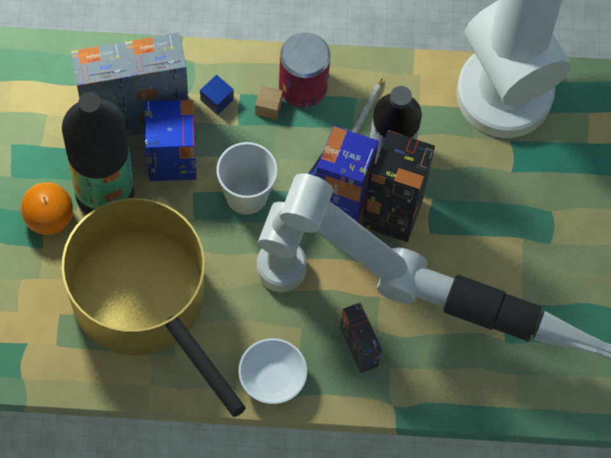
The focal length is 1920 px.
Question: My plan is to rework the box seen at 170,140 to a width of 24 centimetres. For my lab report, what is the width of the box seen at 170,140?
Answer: 7 centimetres.

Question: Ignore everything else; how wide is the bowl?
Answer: 10 centimetres.

